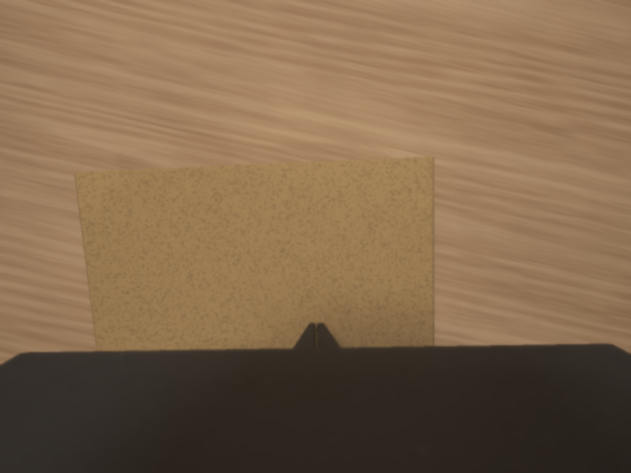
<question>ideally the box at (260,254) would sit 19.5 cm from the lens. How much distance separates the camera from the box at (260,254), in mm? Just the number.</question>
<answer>155</answer>
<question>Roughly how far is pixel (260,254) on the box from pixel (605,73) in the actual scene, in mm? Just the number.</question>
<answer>194</answer>
